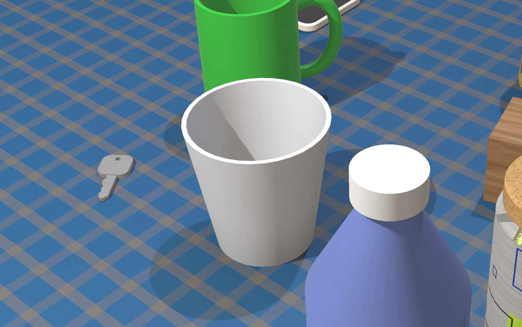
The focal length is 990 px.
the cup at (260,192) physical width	79 mm
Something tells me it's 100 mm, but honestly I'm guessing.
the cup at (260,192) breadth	79 mm
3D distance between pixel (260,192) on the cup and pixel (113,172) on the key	167 mm
